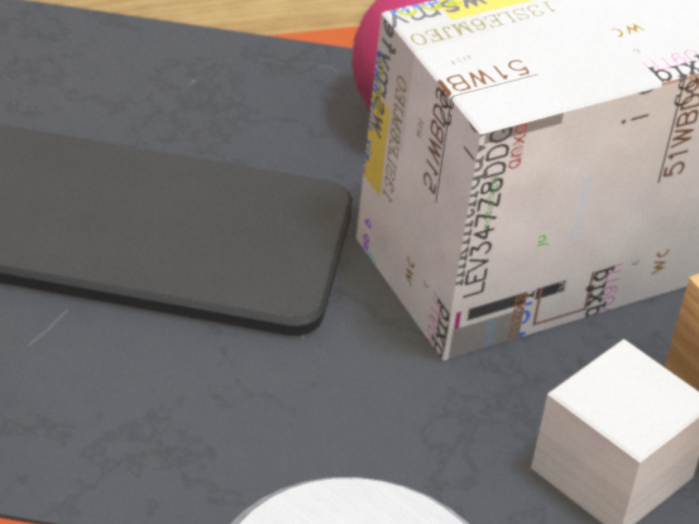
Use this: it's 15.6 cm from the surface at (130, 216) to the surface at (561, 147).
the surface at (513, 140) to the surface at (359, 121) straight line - 15 cm.
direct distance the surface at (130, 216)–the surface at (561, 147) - 15.6 cm.
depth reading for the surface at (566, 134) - 59 cm.
